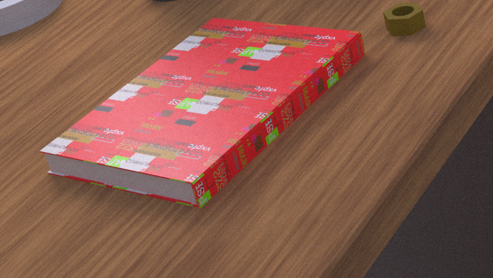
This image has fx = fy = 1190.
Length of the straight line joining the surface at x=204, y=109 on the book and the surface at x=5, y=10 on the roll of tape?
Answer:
Taking depth into account, the surface at x=204, y=109 on the book and the surface at x=5, y=10 on the roll of tape are 12.3 inches apart.
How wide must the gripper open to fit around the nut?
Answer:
The width across the nut works out to 1.1 inches.
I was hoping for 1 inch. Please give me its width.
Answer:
The span of the nut from edge to edge is 1.1 inches.
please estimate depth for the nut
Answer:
The scene depth at the nut is 33.2 inches.
